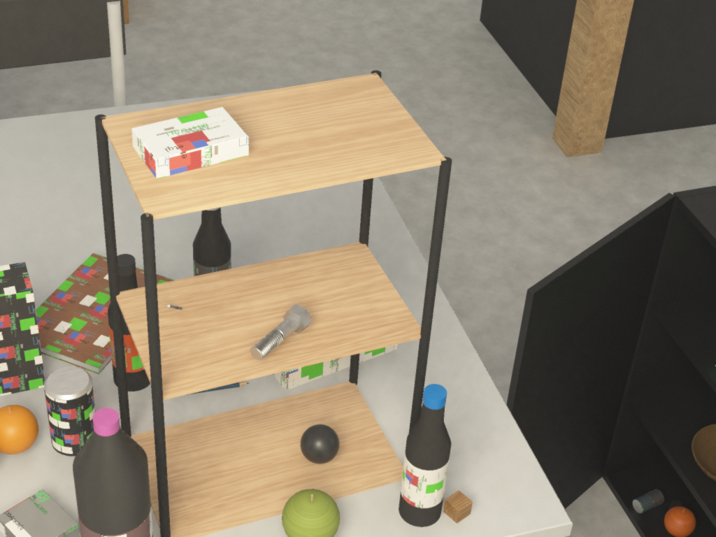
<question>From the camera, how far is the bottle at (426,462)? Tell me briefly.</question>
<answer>Somewhere near 1.68 metres.</answer>
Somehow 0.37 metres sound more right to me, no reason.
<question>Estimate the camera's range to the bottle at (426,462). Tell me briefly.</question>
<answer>Roughly 1.68 metres from the viewpoint.</answer>
